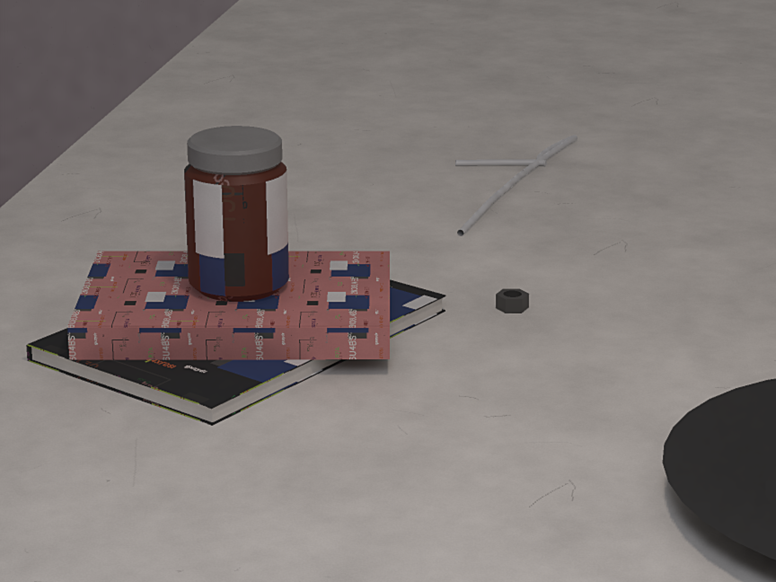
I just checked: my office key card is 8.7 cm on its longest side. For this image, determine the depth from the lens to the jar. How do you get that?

True size ≈ 10.9 cm
Opposite edges: (234, 126), (238, 301)
Size in pixels = √((238 - 234)² + (301 - 126)²) = 175 px
Focal length ≈ 1970 px
Depth = focal length × true size / size in pixels = 1970 × 10.9 / 175 = 122.7 cm
